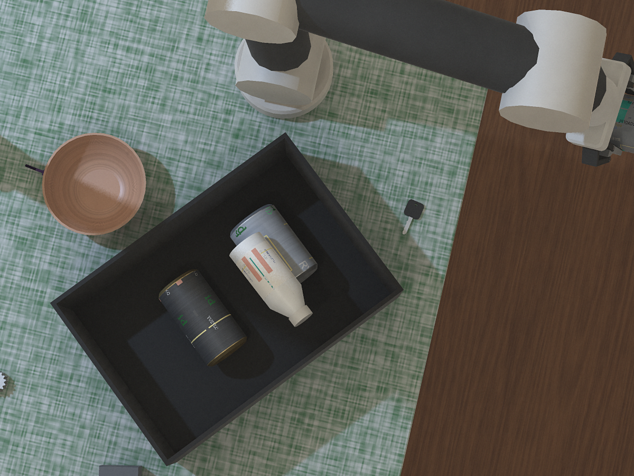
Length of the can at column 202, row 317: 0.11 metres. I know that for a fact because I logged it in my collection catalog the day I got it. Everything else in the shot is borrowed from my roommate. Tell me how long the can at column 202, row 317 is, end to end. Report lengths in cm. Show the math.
Physical span = 11.0 cm (given)
There's nothing to calculate: the length is 11.0 cm.
